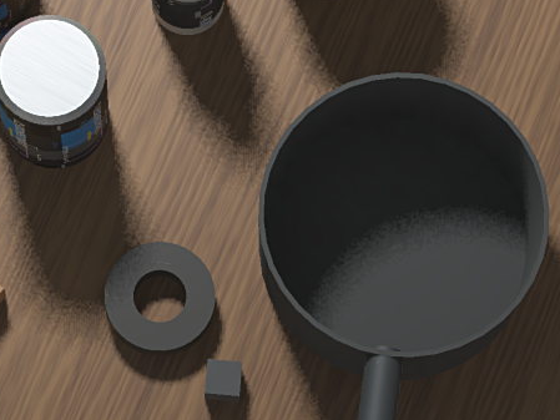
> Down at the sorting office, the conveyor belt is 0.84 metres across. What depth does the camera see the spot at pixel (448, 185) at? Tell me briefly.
Approximately 2.4 metres.
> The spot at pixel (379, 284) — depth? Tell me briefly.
Looks like 2.39 metres.
